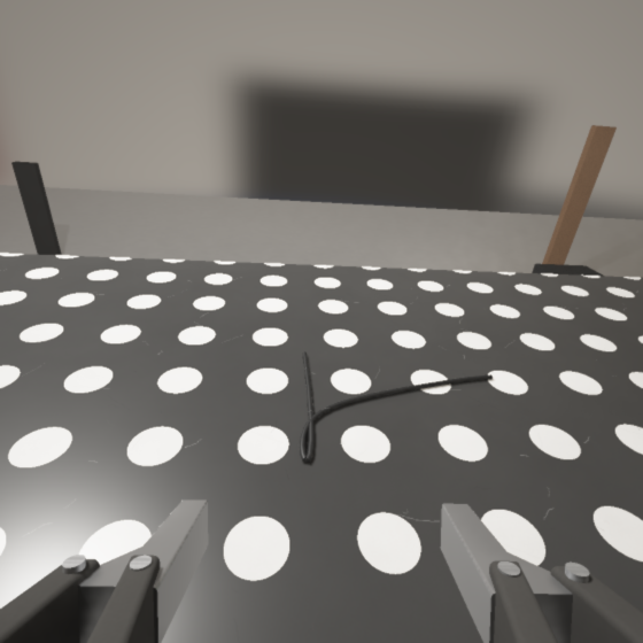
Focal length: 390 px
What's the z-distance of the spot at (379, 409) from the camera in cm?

approx. 24.7 centimetres

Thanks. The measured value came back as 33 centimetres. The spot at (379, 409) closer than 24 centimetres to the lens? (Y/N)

N

